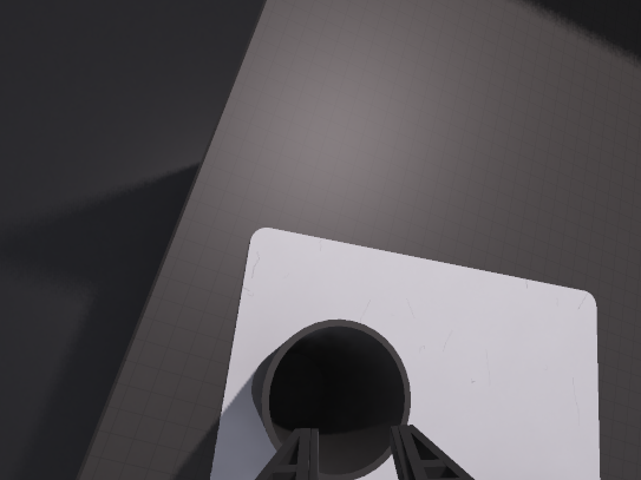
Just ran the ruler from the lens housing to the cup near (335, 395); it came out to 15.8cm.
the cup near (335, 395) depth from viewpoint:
15.8cm
